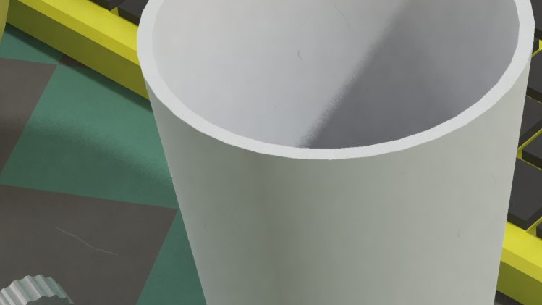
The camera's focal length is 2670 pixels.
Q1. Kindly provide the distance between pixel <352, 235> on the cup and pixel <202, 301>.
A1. around 10.9 cm

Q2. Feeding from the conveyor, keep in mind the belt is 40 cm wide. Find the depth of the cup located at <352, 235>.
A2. around 51.2 cm

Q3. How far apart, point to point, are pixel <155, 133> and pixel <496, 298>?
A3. around 10.3 cm

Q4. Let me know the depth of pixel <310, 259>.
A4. around 51.8 cm

